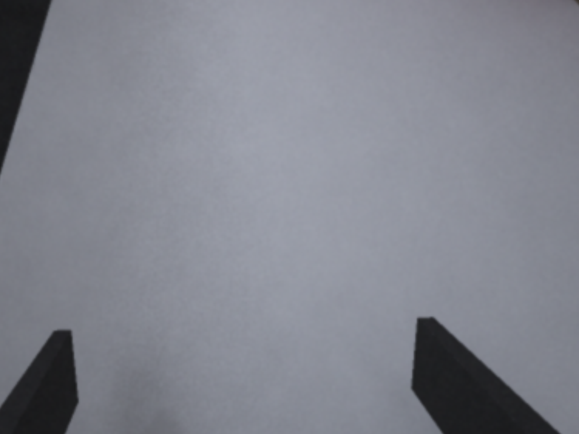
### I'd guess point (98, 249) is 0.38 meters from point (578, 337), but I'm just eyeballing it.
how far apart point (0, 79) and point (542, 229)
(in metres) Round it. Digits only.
1.36

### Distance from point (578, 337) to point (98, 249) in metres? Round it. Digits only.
0.29

